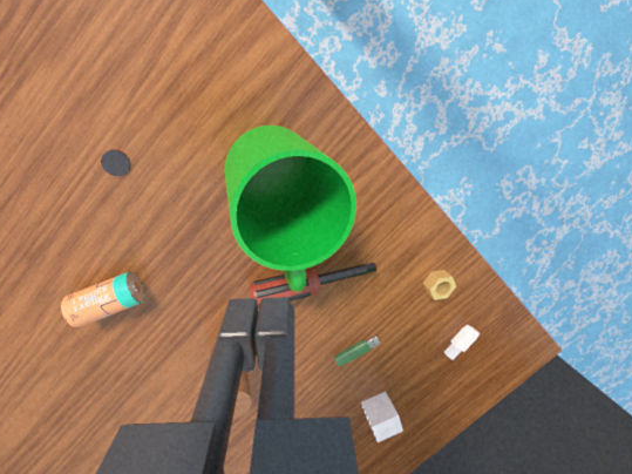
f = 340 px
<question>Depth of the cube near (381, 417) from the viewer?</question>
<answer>388mm</answer>
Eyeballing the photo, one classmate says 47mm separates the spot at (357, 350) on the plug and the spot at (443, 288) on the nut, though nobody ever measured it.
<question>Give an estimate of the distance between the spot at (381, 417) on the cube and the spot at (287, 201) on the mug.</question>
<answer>280mm</answer>
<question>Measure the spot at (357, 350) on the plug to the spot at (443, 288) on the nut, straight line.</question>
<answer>111mm</answer>
